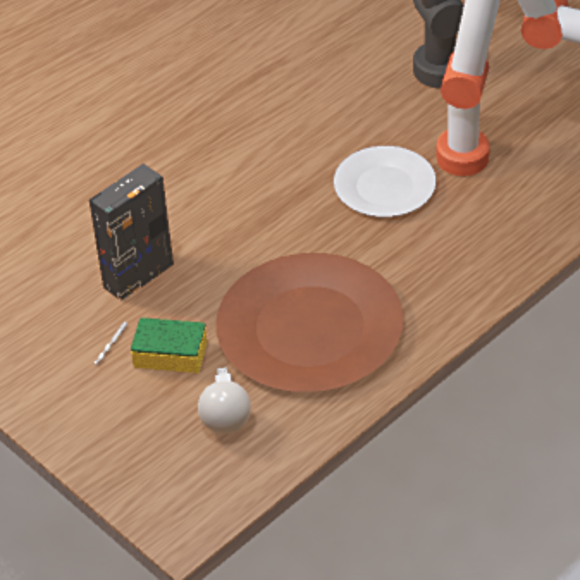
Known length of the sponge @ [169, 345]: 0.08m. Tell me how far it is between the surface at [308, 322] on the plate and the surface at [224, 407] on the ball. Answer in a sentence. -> In the real scene, the surface at [308, 322] on the plate and the surface at [224, 407] on the ball are separated by 0.19m, point to point.
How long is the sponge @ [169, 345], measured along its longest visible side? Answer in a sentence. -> Along its longest axis, the sponge @ [169, 345] measures 0.08m.
